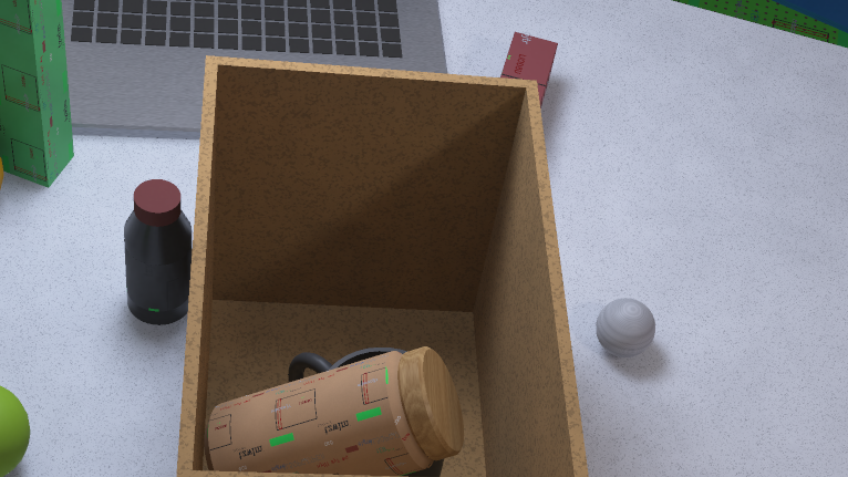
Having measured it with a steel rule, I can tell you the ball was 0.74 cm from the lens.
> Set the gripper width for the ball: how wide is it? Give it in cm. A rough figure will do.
4 cm
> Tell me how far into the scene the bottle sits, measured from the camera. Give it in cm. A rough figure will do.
97 cm
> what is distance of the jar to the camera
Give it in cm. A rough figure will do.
80 cm
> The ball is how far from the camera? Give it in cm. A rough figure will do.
It looks closer to 104 cm, so I'd double-check that 0.74 cm.
